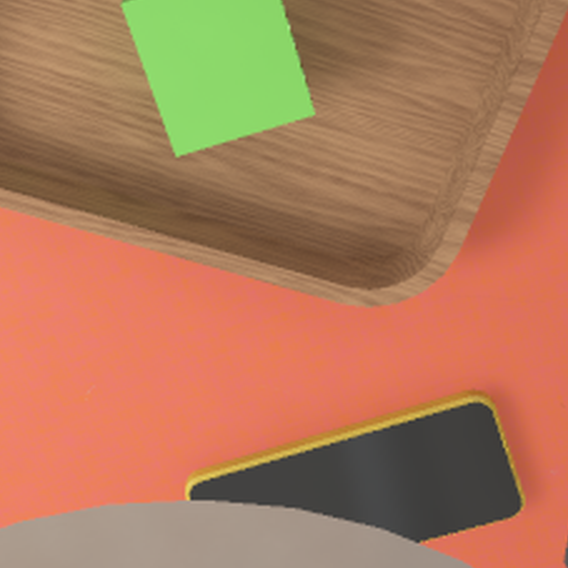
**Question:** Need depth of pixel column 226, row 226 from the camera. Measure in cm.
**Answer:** 41.1

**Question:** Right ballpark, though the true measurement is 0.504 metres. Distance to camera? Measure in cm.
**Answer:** 50.4

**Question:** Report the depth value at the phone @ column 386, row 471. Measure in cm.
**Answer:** 57.5

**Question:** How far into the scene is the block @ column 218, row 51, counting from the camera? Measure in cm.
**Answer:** 42.5

